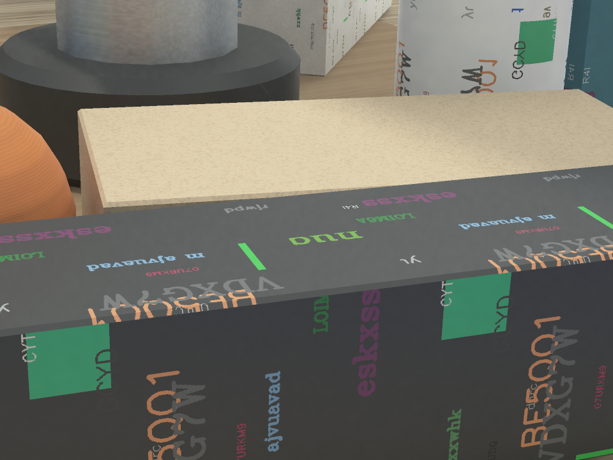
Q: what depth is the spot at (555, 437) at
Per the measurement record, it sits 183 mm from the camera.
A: The depth is 183 mm.
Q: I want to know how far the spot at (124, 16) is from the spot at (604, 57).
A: 135 mm
